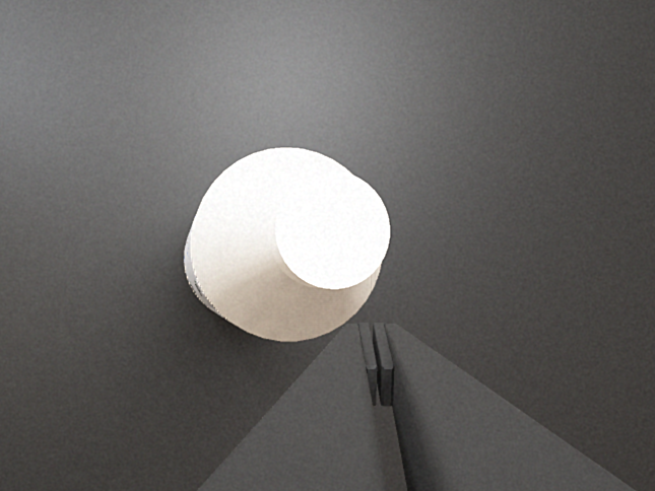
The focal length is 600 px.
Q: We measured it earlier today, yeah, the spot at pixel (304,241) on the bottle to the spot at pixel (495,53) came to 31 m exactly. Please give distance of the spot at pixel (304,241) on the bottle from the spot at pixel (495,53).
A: That 31 m doesn't fit this picture. I'd estimate 0.28 m.
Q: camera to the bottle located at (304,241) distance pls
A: approx. 0.151 m
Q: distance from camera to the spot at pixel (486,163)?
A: approx. 0.372 m
